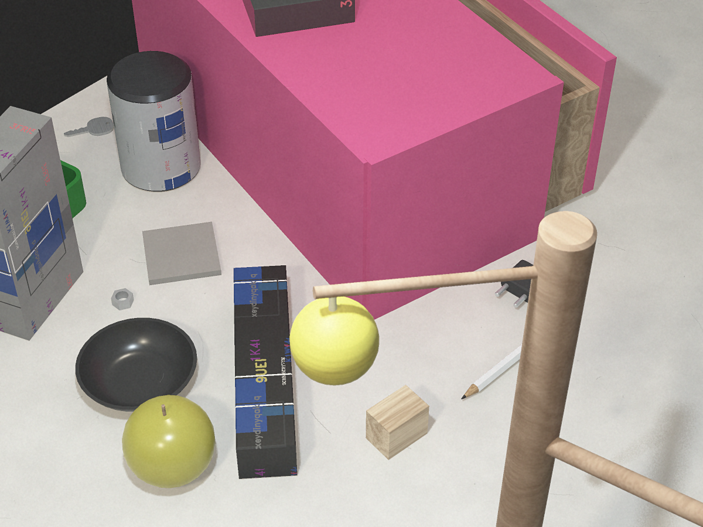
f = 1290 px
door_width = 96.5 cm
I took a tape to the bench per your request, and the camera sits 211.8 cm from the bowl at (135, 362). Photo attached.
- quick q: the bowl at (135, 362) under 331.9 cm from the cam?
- yes
